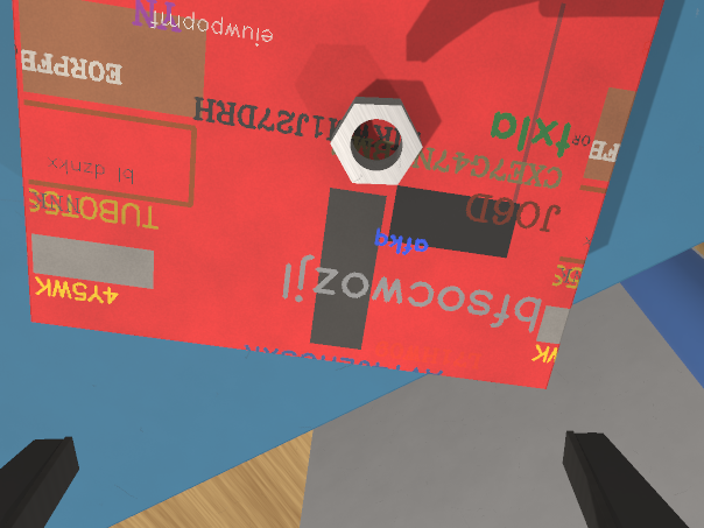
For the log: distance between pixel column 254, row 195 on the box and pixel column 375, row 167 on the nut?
They're about 4.5 centimetres apart.
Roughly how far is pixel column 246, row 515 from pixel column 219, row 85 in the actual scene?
It comes to 117 centimetres.
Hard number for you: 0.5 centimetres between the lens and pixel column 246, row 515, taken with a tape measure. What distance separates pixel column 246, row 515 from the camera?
That 0.5 centimetres doesn't fit this picture. I'd estimate 125.4 centimetres.
